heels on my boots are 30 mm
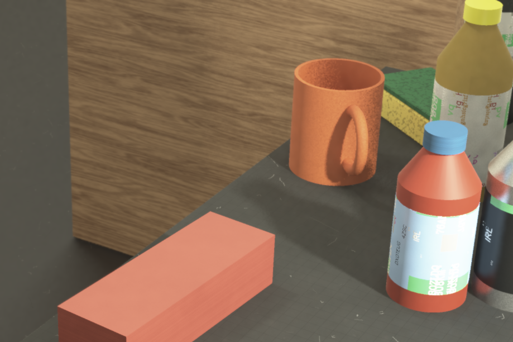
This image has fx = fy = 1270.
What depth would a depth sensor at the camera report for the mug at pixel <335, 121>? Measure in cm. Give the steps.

Real size ≈ 7.6 cm
Edges: (291, 119), (379, 124)
Size in the image = √((379 − 291)² + (124 − 119)²) = 88 px
Distance = focal length × real size / size in the image = 1270 × 7.6 / 88 = 109.7 cm
